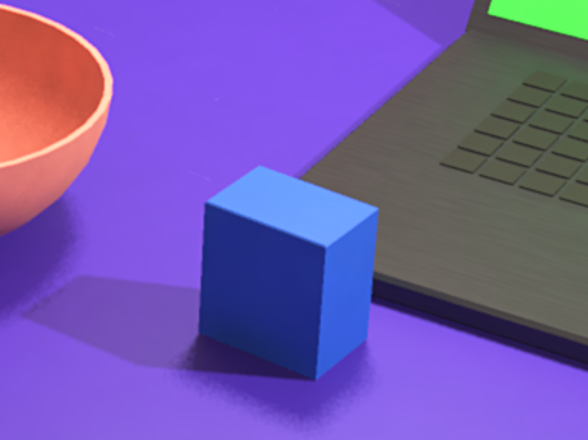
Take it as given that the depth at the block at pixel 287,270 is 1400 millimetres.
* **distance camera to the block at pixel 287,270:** 1400 millimetres
